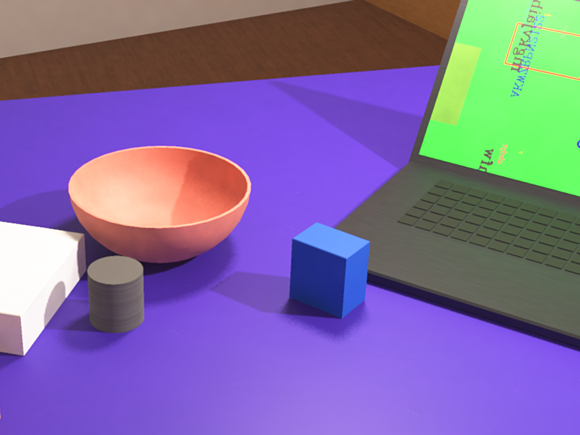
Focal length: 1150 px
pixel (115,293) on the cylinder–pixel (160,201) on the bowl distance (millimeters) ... 216
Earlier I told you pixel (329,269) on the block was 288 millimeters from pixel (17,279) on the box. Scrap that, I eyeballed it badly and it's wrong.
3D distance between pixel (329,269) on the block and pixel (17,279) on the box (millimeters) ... 265
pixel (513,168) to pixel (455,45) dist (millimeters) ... 155
